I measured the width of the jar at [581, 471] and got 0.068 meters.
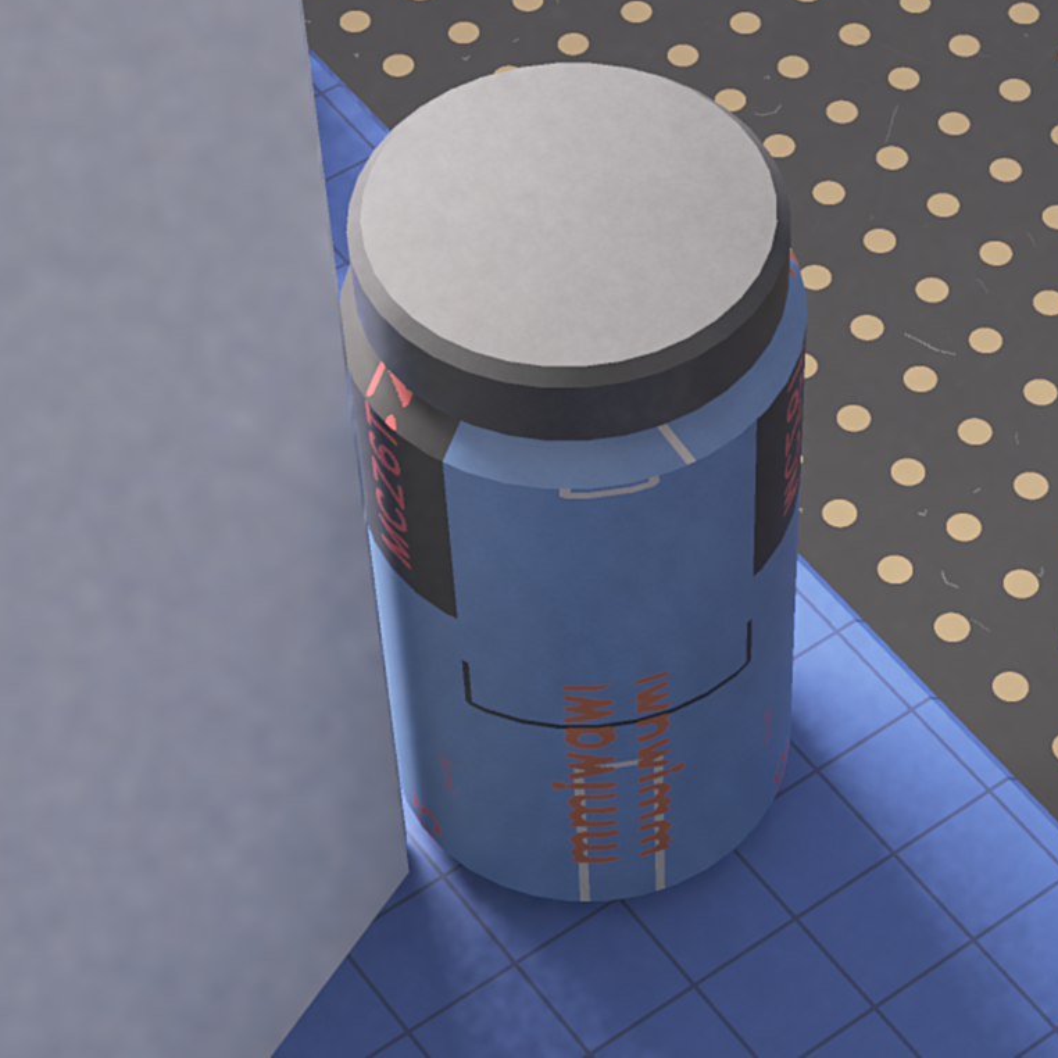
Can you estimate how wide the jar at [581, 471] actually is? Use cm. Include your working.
Physical size ≈ 6.8 cm (your figure)
So the width is 6.8 cm.
